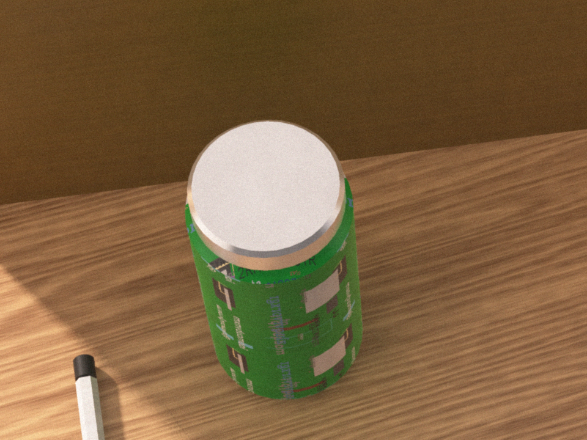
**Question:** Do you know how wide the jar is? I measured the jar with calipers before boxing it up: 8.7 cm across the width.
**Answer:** 8.7 cm

